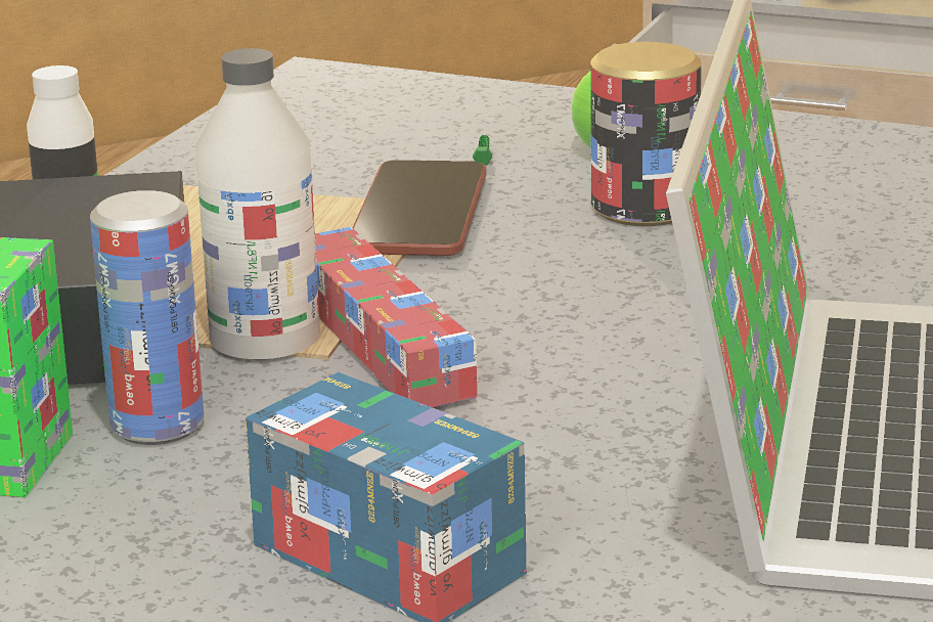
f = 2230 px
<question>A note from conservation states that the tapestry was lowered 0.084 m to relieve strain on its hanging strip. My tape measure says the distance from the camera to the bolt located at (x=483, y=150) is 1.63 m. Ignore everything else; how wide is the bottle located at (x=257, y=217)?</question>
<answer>0.07 m.</answer>
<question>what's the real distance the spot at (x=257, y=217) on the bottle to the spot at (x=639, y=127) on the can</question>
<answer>0.31 m.</answer>
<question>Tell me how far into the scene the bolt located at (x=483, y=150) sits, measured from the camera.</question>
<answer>1.63 m.</answer>
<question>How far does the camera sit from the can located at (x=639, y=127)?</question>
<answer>1.48 m.</answer>
